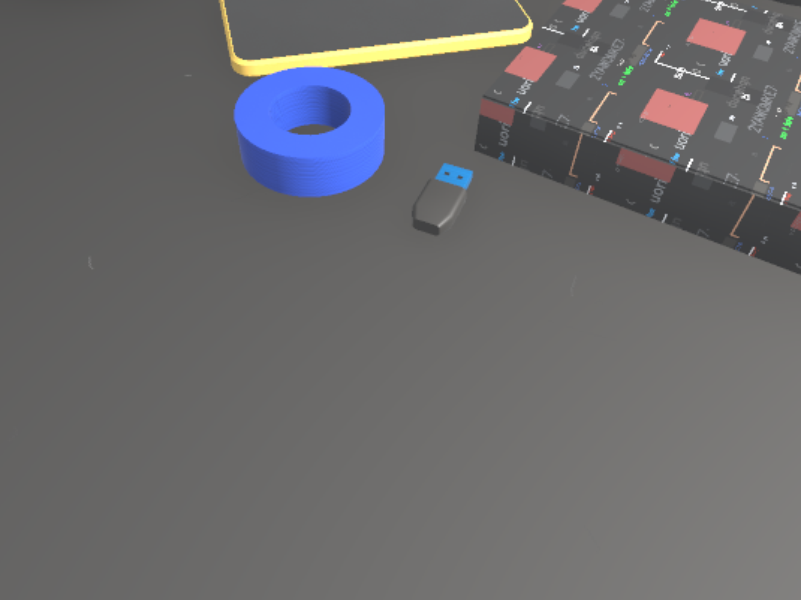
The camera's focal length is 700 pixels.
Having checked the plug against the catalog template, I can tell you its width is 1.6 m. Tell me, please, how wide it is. 1.6 m can't be right. It looks like about 1.6 centimetres.
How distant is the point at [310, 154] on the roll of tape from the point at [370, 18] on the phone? 11.7 centimetres.
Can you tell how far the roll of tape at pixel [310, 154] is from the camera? 25.4 centimetres.
